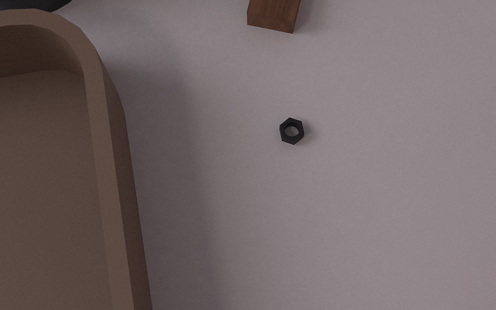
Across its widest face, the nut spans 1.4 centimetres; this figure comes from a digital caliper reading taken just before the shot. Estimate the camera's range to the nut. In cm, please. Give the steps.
True size ≈ 1.4 cm (given)
Opposite edges: (280, 133), (303, 128)
Size in the image = √((303 - 280)² + (133 - 128)²) = 24 px
Focal length ≈ 640 px
Distance from the camera = focal length · true size / size in the image = 640 · 1.4 / 24 = 37.3 cm
